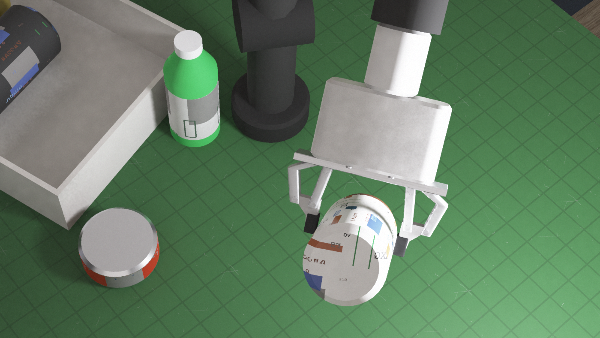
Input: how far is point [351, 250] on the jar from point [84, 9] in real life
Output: About 26.2 inches
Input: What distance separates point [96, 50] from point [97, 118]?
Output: About 4.1 inches
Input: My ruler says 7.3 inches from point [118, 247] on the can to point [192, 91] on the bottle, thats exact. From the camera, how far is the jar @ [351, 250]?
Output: About 29.3 inches
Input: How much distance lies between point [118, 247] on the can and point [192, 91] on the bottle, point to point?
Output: 7.3 inches
